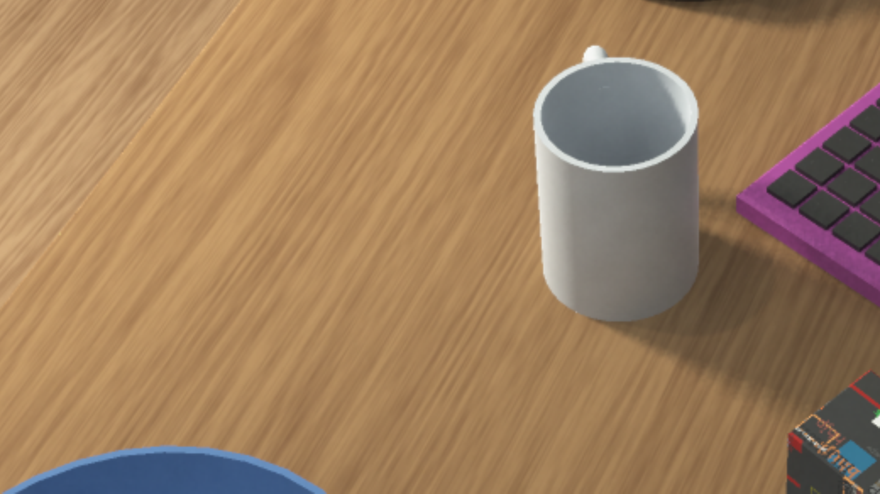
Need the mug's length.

Roughly 4.4 in.

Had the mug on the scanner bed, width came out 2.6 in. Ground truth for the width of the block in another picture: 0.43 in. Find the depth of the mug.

Roughly 39.7 in.

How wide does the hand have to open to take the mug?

2.6 in.

